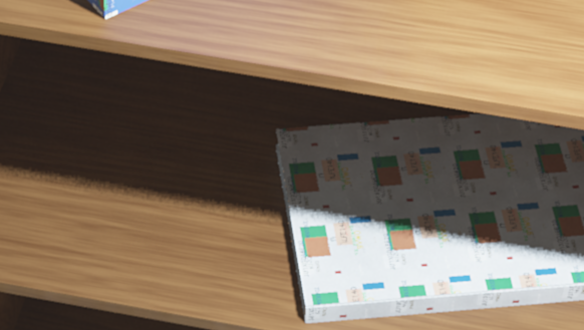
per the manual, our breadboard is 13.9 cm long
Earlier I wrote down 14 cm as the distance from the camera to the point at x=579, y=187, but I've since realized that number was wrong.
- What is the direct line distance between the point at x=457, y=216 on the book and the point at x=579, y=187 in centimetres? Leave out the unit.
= 8.7
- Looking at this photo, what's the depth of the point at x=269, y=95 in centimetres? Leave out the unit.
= 142.2
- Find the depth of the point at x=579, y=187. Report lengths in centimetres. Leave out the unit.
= 135
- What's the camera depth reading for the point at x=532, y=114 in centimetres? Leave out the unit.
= 109.7
